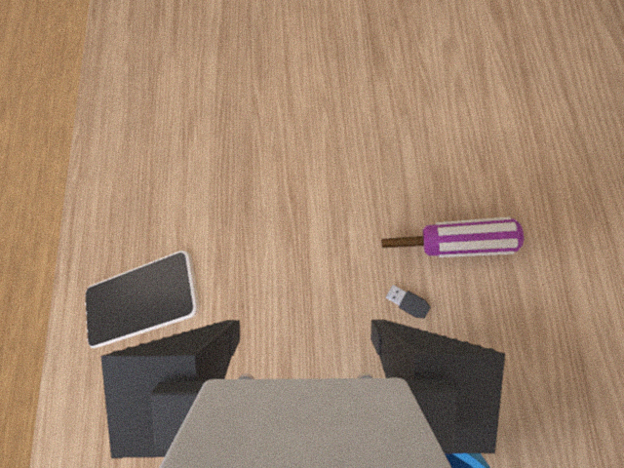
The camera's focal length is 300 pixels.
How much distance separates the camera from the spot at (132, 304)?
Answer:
~12.4 inches
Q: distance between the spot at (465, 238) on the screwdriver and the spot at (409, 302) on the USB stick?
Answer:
~2.5 inches
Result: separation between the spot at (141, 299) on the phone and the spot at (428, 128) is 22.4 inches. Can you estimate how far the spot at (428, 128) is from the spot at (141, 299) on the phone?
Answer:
22.4 inches
